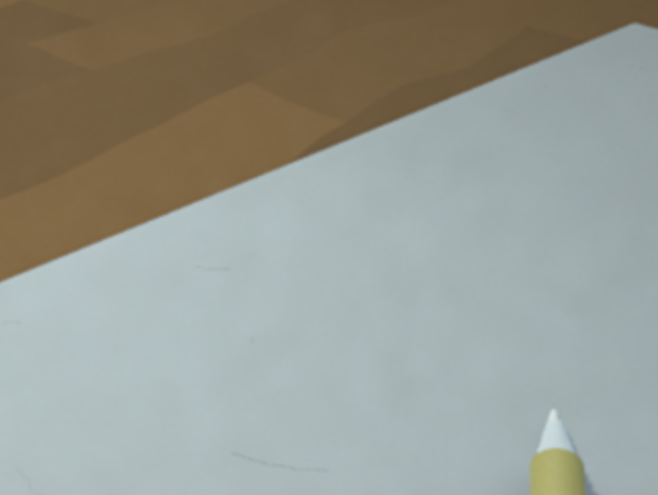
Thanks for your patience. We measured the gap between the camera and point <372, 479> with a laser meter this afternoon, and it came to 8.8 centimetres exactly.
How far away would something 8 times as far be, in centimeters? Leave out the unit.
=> 70.4
